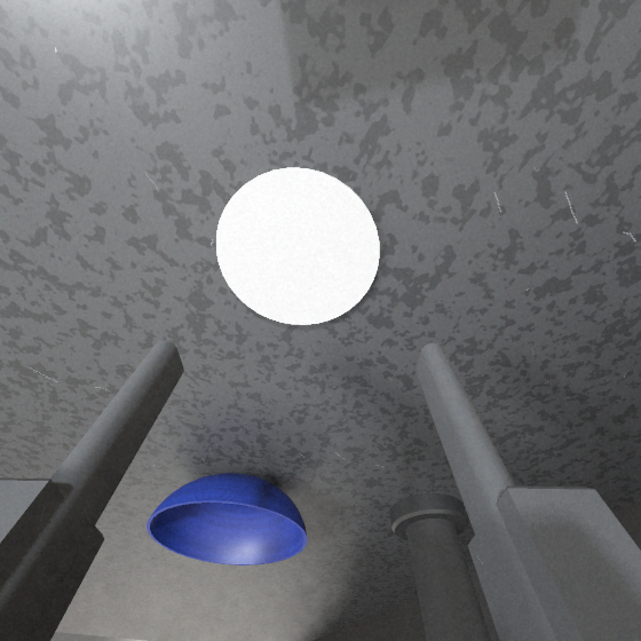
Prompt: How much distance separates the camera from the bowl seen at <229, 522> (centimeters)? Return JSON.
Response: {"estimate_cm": 36.3}

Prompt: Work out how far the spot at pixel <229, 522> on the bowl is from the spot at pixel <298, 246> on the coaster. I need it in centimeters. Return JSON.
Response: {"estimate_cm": 36.5}

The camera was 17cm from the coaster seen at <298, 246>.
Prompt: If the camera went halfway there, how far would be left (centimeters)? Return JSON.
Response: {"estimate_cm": 8.5}

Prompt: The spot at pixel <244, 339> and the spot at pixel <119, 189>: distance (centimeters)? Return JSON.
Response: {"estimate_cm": 11.5}

